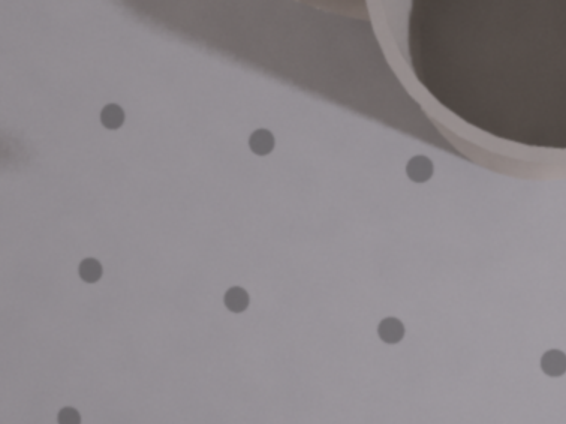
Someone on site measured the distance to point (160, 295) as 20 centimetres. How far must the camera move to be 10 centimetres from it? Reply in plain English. That comes to 10 centimetres.
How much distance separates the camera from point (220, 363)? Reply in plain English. That's 19.6 centimetres.
